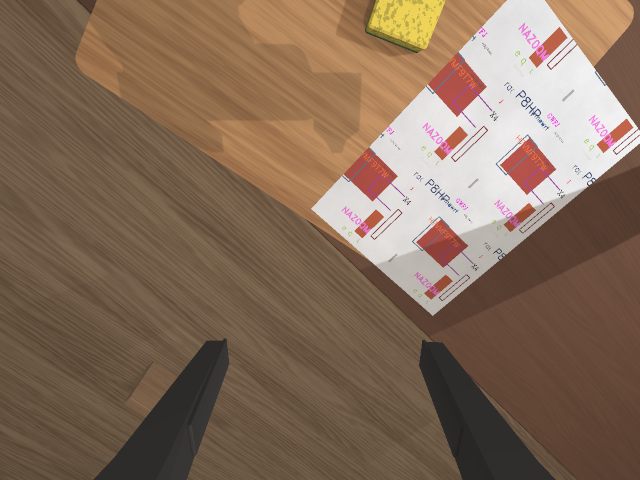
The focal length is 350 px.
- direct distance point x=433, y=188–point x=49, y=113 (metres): 1.369
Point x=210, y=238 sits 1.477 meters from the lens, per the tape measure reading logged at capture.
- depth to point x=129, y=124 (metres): 1.314
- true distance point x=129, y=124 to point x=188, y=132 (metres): 1.118
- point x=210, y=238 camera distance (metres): 1.477
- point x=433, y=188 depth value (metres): 0.425
